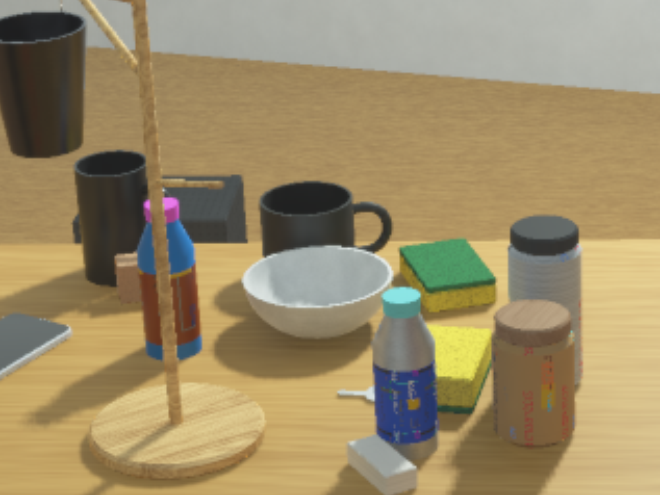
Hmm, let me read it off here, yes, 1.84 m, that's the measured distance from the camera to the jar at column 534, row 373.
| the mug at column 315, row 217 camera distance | 2.19 m |
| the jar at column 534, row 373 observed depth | 1.84 m |
